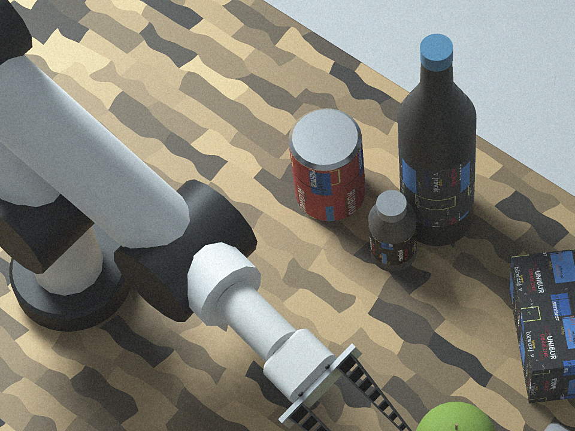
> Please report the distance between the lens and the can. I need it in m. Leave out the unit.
1.77
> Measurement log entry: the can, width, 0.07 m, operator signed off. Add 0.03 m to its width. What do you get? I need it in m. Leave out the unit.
0.1
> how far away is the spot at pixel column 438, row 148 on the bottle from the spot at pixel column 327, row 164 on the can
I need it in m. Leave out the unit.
0.13
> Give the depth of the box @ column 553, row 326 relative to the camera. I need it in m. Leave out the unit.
1.65
